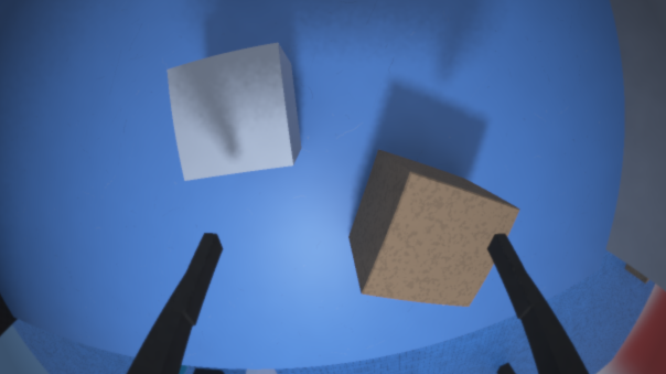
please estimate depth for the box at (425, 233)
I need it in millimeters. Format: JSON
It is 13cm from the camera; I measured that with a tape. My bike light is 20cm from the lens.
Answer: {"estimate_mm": 130}
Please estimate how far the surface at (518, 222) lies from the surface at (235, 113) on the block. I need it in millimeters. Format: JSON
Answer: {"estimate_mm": 258}
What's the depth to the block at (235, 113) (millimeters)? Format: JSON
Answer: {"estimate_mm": 120}
